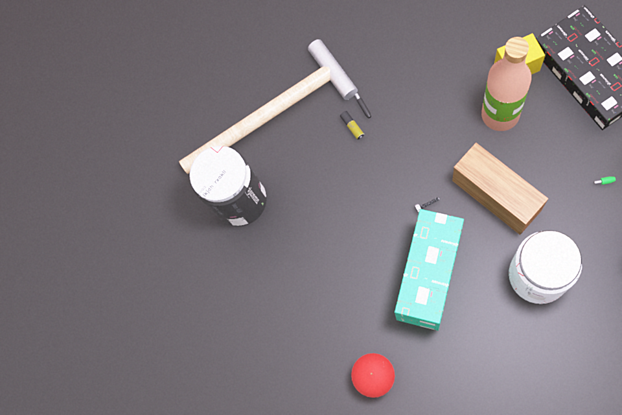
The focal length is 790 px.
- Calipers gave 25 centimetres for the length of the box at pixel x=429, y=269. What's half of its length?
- 12.5 centimetres.
